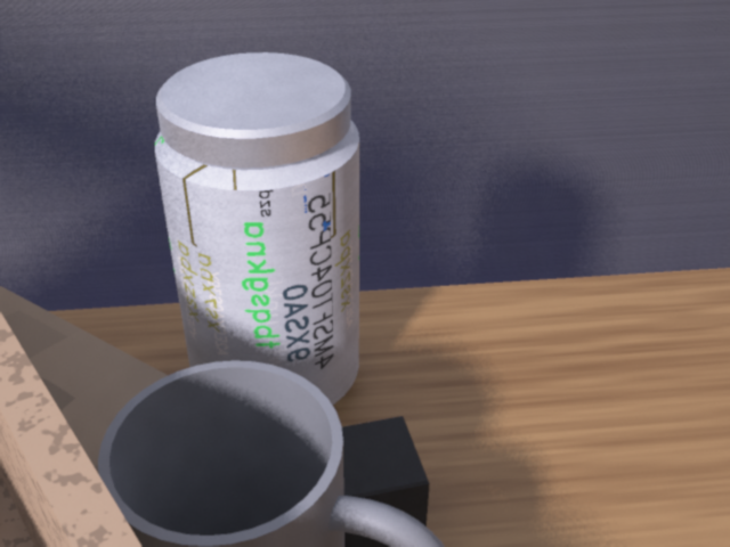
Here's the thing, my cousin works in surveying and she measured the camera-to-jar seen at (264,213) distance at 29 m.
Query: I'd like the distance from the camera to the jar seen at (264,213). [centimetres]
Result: That 29 m doesn't fit this picture. I'd estimate 28.9 cm.
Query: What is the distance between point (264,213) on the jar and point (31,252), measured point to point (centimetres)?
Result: 60.5 cm
